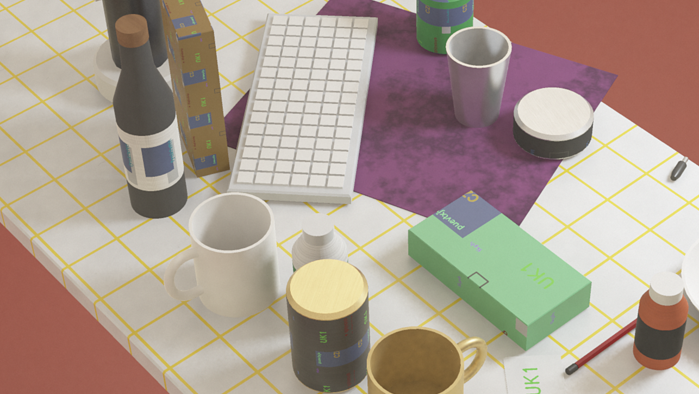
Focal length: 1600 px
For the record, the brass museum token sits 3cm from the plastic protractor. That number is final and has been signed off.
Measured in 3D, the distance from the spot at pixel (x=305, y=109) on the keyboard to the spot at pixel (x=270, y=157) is 8cm.
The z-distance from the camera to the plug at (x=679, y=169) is 167cm.
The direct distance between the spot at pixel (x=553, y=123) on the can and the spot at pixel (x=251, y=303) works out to 39cm.
